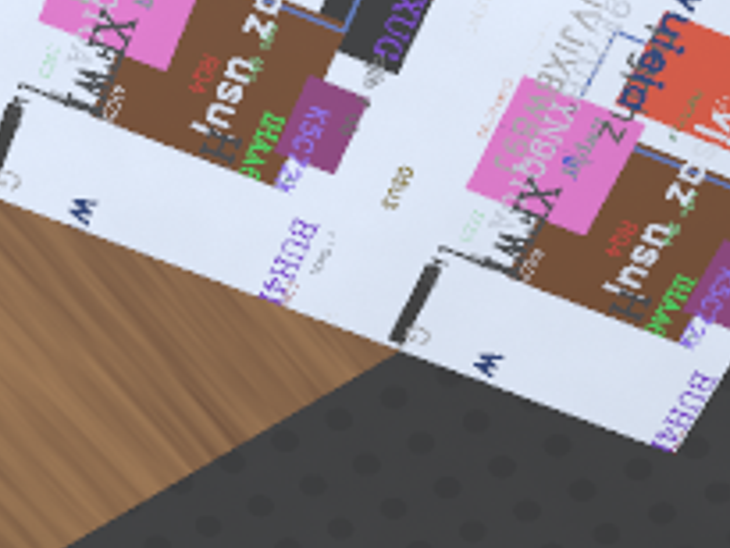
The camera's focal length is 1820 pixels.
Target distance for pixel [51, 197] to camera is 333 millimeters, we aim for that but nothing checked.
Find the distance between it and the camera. Approximately 412 millimeters
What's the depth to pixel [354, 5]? Approximately 387 millimeters
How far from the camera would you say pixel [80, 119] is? Approximately 402 millimeters
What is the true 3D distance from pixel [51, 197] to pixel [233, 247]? Approximately 43 millimeters
